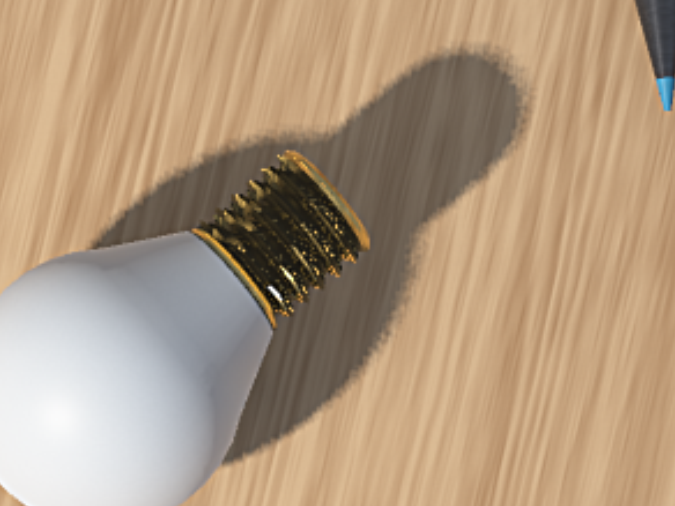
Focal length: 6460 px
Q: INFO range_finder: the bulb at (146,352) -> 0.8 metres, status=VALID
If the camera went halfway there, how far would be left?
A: 0.4 metres
